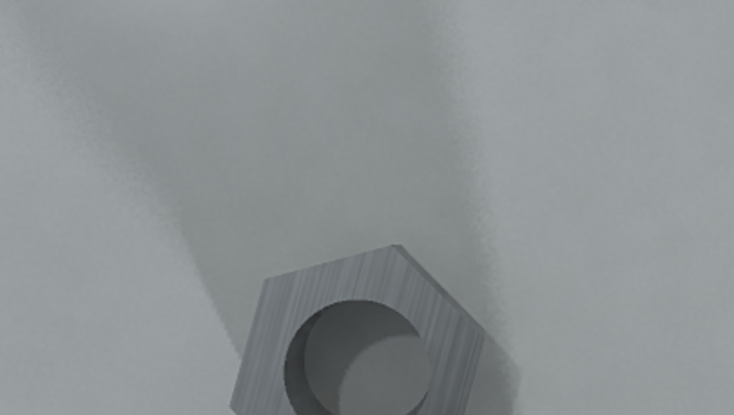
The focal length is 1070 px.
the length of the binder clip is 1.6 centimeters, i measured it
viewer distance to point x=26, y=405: 13.9 centimeters.
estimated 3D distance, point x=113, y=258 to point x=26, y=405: 2.1 centimeters.
